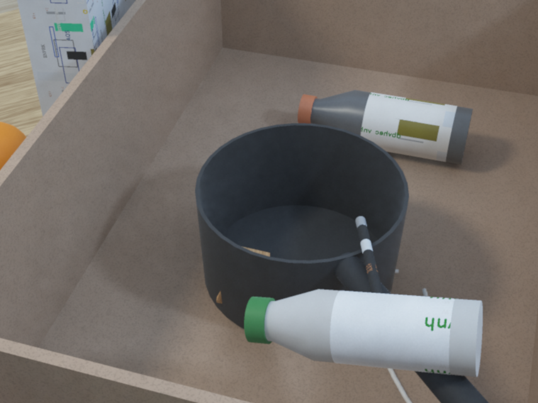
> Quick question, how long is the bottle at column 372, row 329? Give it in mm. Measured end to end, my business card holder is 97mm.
145 mm.
